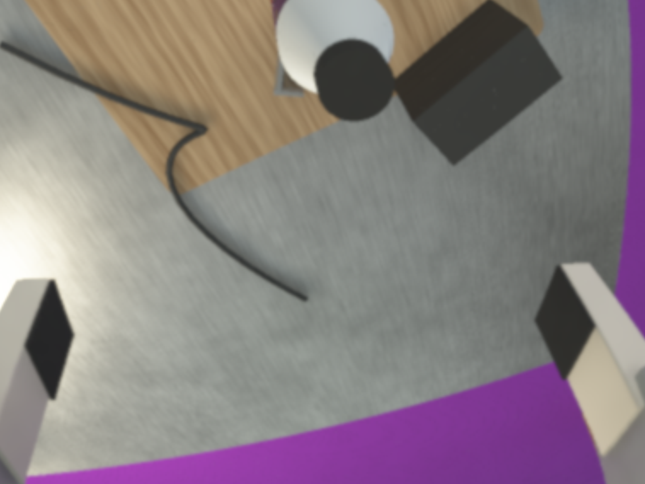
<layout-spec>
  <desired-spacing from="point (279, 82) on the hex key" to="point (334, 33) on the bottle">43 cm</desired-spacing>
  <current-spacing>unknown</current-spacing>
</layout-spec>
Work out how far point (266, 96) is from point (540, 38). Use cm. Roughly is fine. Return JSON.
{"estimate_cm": 21}
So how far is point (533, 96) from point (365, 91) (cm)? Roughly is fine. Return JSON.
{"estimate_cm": 18}
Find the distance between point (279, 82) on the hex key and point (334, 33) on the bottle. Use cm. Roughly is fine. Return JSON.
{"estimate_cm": 16}
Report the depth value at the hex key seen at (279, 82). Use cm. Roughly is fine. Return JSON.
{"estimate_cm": 36}
